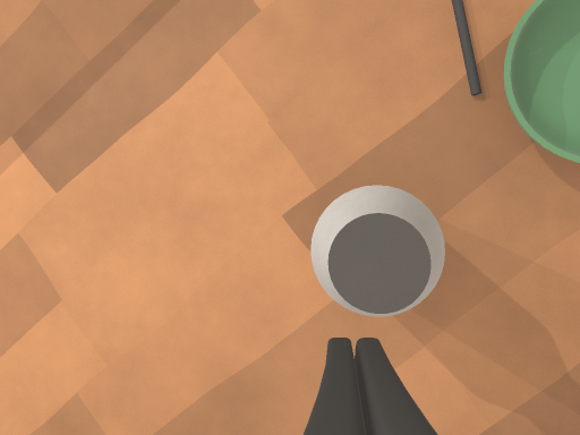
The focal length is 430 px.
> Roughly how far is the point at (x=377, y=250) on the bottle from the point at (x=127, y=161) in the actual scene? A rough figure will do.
21 cm
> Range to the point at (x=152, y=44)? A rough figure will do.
28 cm
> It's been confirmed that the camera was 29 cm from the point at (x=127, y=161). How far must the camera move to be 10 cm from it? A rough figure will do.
19 cm
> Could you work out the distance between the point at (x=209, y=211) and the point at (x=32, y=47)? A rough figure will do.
17 cm
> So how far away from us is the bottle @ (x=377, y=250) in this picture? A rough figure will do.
13 cm
